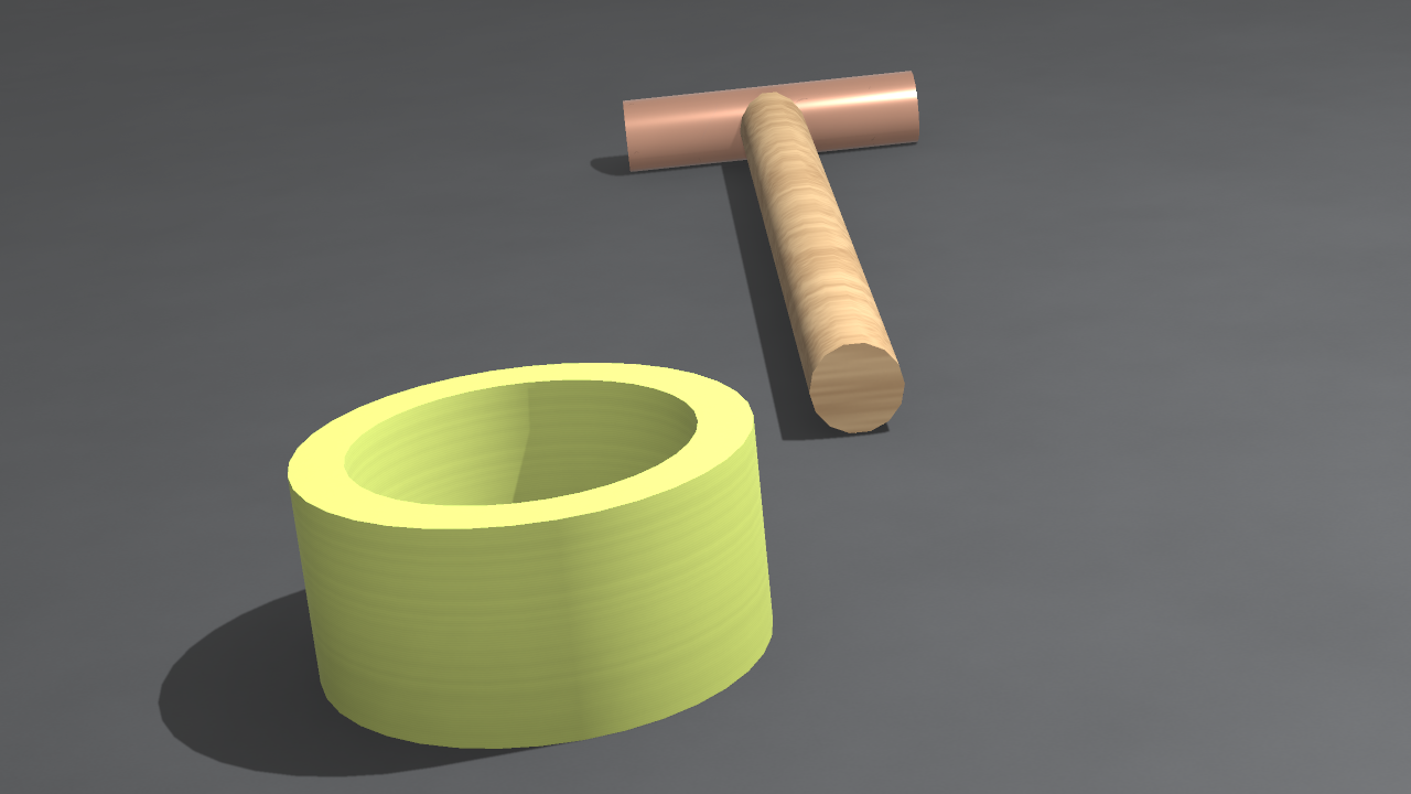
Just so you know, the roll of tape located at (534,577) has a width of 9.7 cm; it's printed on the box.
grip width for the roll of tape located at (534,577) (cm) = 9.7
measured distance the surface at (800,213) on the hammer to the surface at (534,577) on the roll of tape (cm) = 30.5
